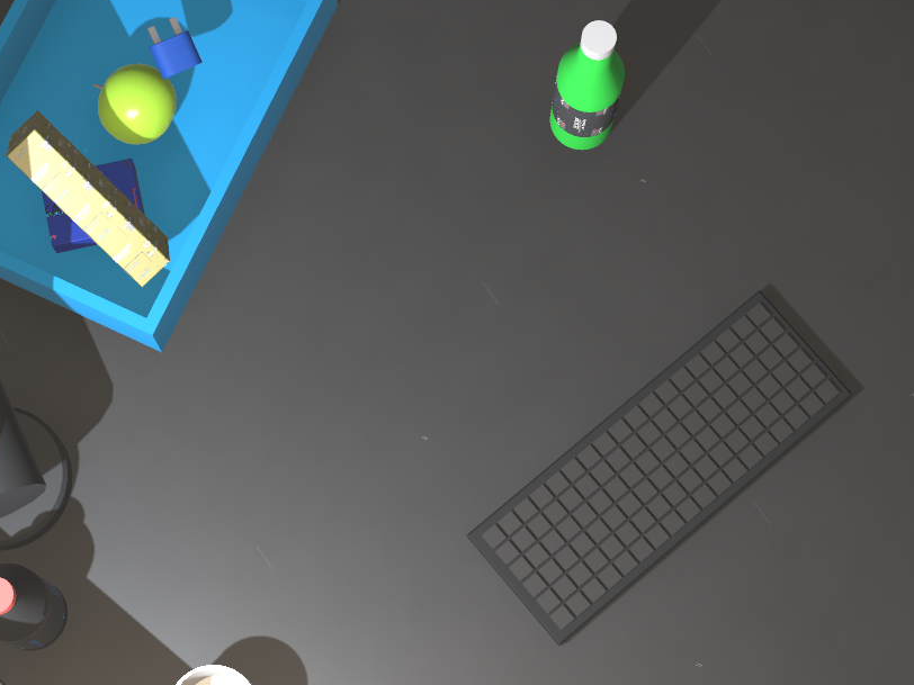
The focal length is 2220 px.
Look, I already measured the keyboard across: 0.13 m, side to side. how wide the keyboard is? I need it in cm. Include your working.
Physical size = 13.0 cm (your figure)
Answer: 13.0 cm
